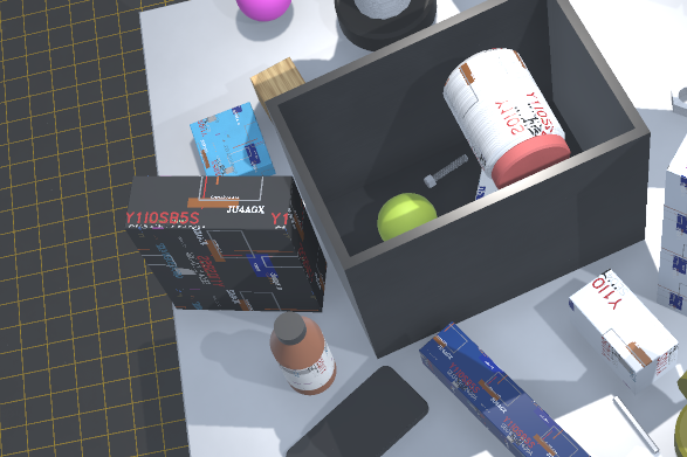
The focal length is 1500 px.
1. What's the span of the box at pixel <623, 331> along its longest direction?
0.11 m
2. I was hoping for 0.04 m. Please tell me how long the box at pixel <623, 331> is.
0.11 m
